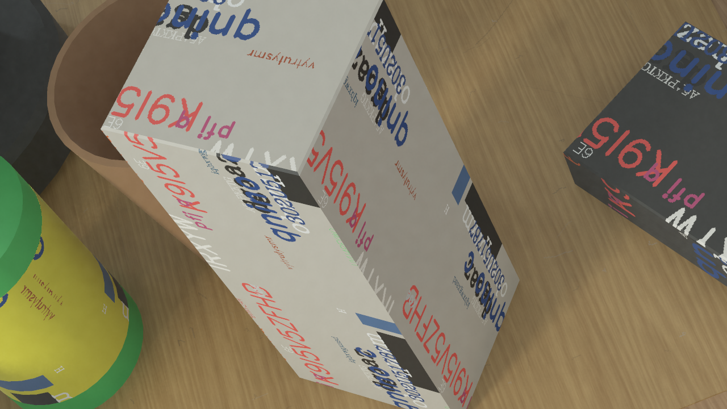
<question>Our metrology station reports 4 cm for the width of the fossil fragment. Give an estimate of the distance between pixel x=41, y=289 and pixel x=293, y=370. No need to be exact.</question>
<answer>approx. 11 cm</answer>
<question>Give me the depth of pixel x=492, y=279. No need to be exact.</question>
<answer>approx. 65 cm</answer>
